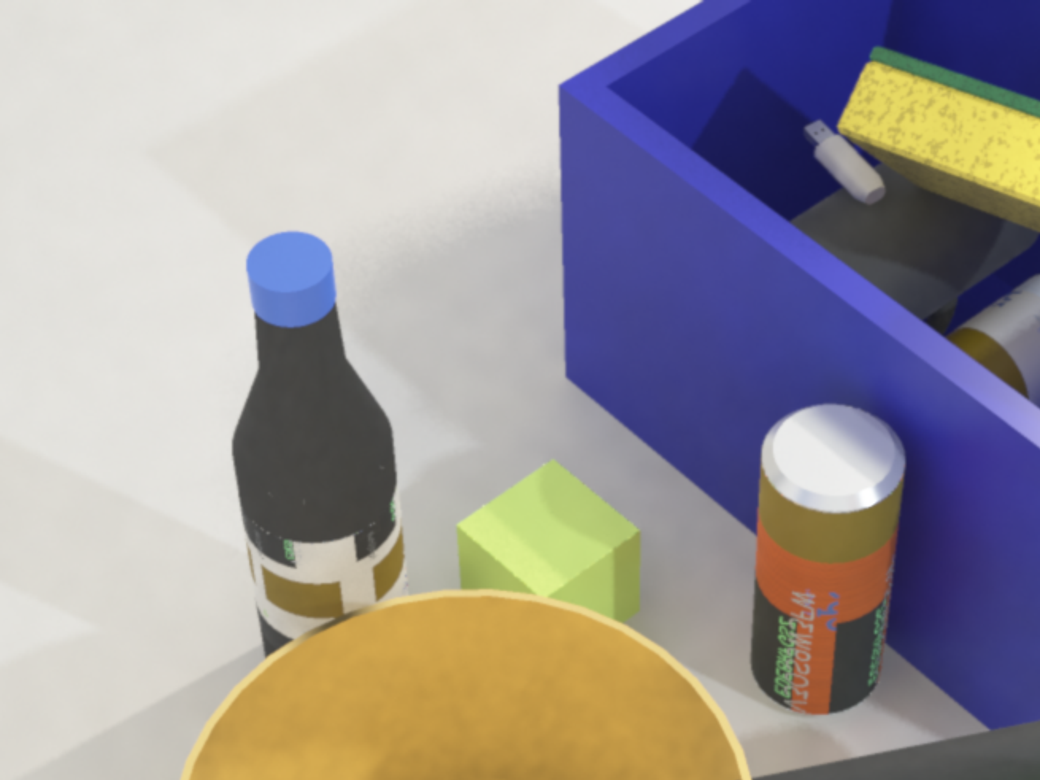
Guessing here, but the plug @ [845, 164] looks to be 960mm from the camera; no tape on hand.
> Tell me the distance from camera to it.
1158mm.
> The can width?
52mm.
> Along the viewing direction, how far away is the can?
1034mm.
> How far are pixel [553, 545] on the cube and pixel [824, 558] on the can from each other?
124mm.
